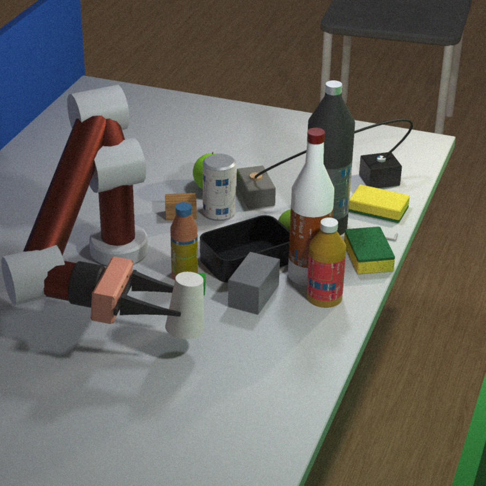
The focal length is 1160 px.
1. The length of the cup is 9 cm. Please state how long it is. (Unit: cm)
9 cm
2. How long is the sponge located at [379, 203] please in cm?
9 cm
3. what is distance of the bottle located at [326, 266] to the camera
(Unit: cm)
163 cm
